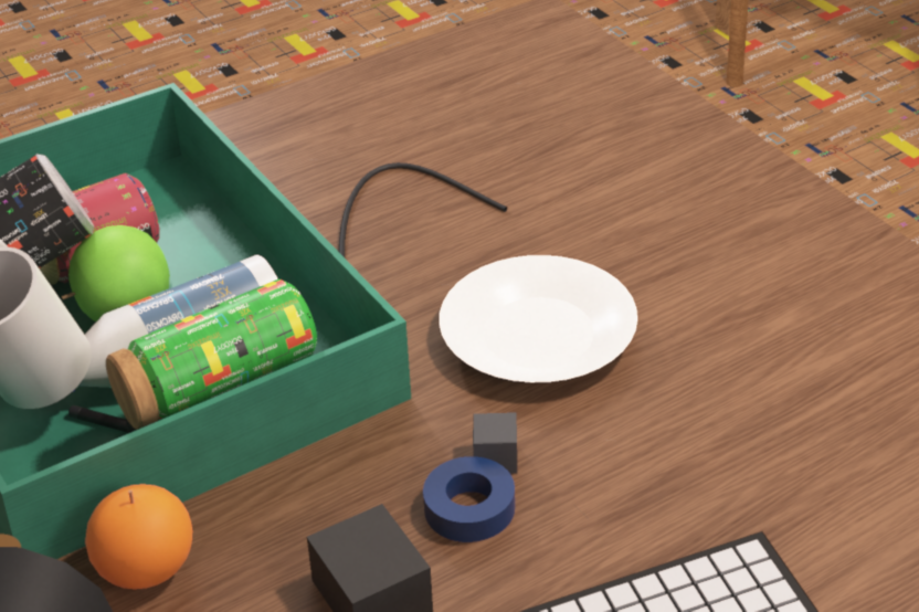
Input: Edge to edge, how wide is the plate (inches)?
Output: 6
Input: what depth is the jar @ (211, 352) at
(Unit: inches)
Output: 46.6
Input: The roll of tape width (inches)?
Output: 2.4
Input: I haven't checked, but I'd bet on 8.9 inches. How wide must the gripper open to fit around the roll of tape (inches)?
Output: 2.4
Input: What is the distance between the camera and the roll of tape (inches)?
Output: 45.7
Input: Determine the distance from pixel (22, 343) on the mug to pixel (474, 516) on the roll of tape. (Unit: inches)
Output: 13
